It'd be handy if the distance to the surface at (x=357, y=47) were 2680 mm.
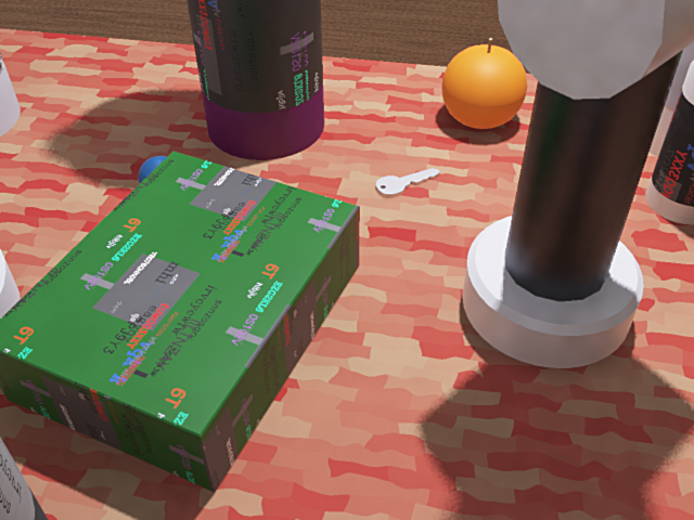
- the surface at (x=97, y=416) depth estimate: 365 mm
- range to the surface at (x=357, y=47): 2272 mm
